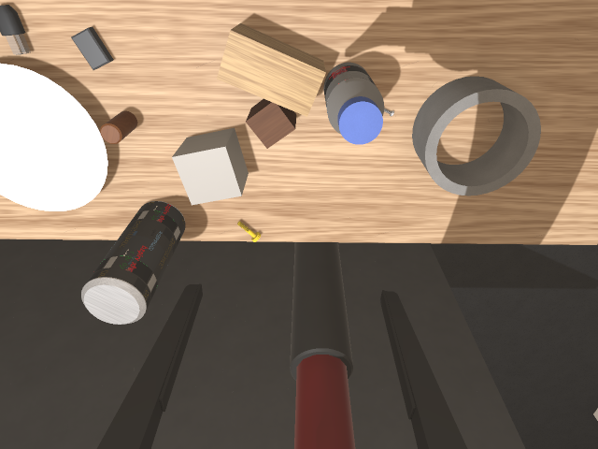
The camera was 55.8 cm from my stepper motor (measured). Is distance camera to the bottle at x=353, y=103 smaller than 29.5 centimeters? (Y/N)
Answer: Y
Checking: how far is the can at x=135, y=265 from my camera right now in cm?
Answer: Approx. 32.7 centimeters
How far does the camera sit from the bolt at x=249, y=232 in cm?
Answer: Approx. 42.7 centimeters
